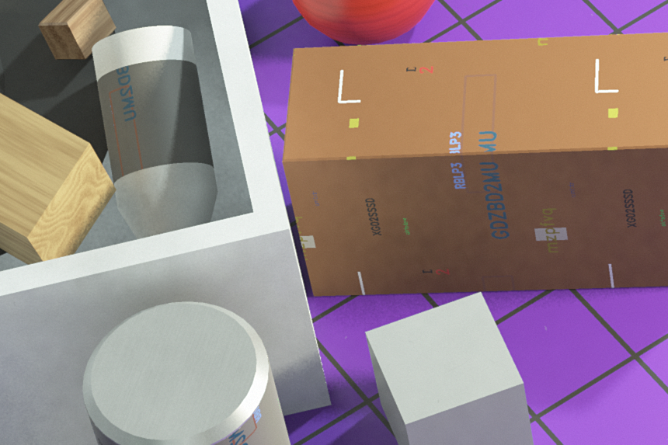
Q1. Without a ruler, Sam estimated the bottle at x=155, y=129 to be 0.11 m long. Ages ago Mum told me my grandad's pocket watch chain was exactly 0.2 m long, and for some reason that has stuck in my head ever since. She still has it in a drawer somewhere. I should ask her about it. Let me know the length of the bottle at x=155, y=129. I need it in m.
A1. 0.09 m

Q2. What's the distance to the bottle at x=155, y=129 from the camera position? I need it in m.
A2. 1.45 m

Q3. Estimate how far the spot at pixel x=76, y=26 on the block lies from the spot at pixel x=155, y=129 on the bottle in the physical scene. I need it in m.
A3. 0.07 m

